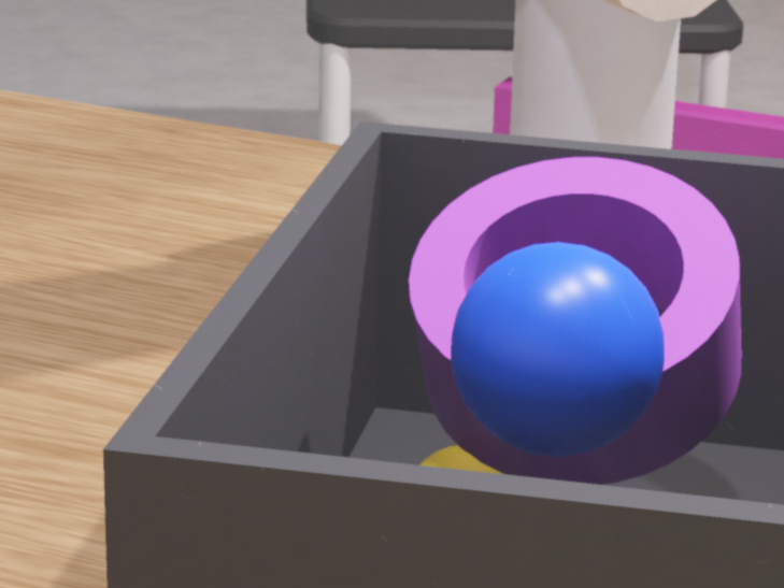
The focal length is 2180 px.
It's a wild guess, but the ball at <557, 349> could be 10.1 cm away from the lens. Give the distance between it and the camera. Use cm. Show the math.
True size ≈ 6.5 cm
Edges: (451, 349), (664, 349)
Apparent size = 664 − 451 = 213 px
Distance = focal length × true size ÷ apparent size = 2180 × 6.5 ÷ 213 = 66.5 cm
